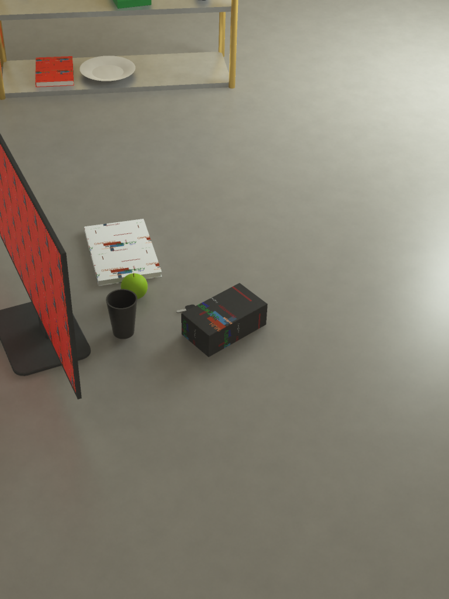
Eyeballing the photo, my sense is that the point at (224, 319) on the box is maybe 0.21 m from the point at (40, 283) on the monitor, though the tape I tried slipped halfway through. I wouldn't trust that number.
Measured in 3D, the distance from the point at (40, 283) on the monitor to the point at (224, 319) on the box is 0.41 m.
